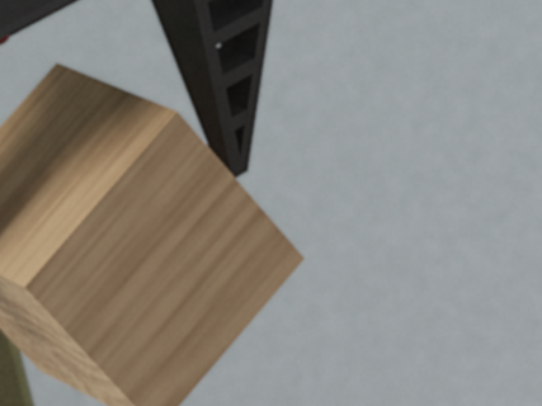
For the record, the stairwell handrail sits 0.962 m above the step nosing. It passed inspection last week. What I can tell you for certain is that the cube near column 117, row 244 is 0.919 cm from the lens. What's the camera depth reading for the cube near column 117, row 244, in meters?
That 0.919 cm doesn't fit this picture. I'd estimate 0.919 m.
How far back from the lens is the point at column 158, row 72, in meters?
2.838 m.
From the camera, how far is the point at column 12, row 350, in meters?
2.196 m.
